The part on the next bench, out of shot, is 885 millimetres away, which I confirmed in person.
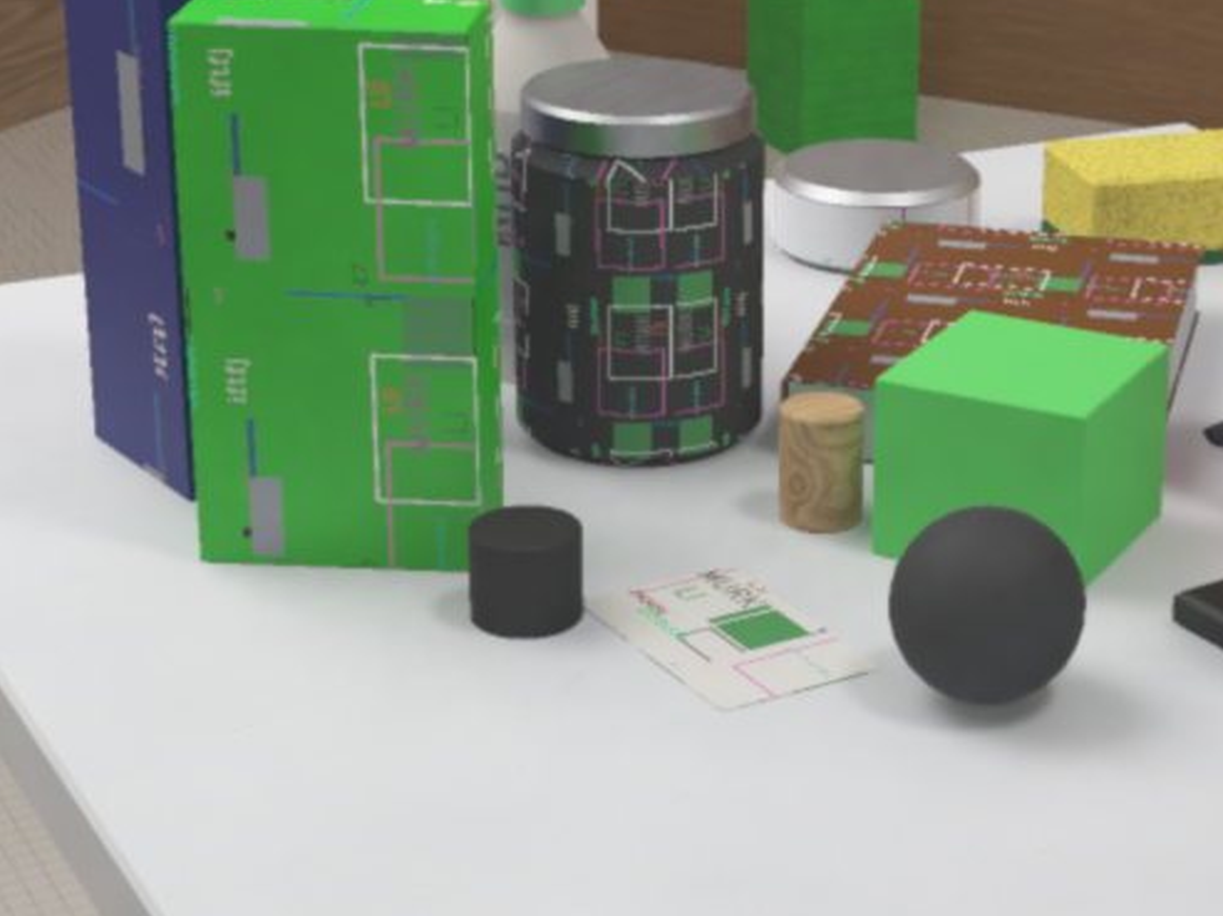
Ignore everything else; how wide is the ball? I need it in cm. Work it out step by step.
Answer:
Distance from the camera ≈ 88.3 cm
Endpoints: (889, 605), (1085, 605)
Size in pixels = 1085 - 889 = 196 px
Focal length ≈ 3150 px
Actual size = distance from the camera * size in pixels / focal length = 88.3 * 196 / 3150 = 5.5 cm
